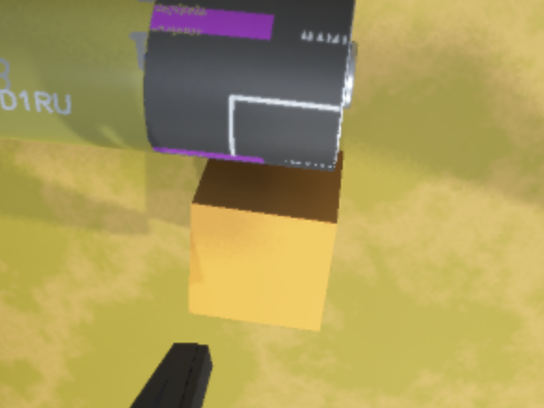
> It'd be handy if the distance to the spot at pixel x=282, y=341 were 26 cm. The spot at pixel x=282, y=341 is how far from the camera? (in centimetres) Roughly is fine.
about 19 cm
